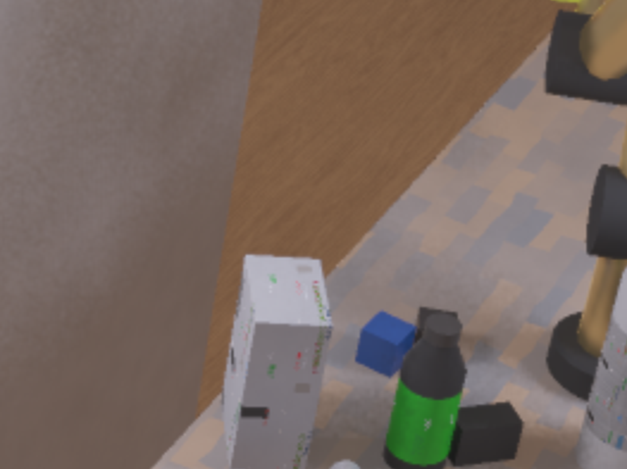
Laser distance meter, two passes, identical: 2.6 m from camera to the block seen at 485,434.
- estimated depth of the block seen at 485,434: 2.6 m
